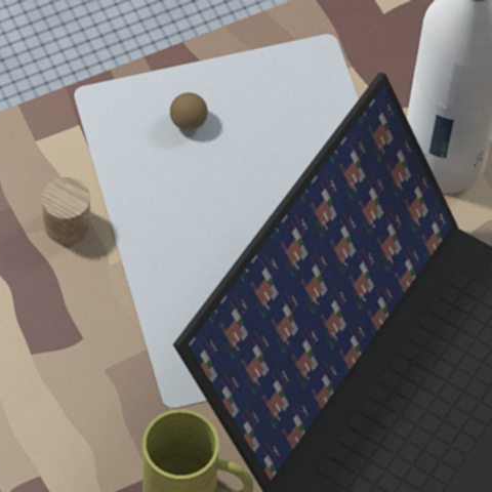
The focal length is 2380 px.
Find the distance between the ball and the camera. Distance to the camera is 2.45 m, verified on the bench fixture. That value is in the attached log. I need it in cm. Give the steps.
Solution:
Distance ≈ 245.0 cm (as stated)
So the depth is 245.0 cm.
